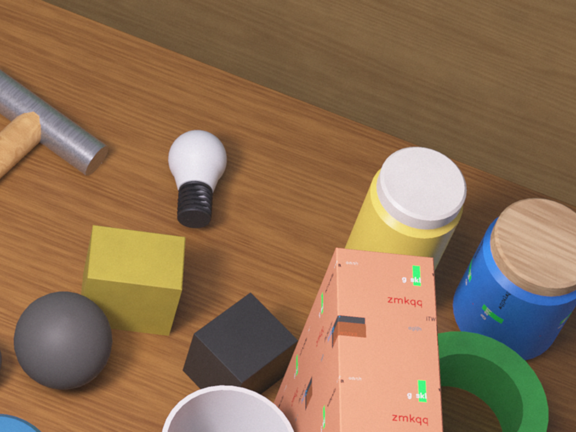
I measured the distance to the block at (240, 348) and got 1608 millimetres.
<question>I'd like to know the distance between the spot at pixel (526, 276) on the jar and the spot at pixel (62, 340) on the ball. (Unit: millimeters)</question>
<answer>I get 399 mm.</answer>
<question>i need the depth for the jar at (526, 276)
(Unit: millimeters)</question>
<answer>1627 mm from the camera.</answer>
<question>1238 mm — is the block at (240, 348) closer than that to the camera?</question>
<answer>no</answer>
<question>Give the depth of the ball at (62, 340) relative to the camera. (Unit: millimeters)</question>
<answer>1566 mm from the camera.</answer>
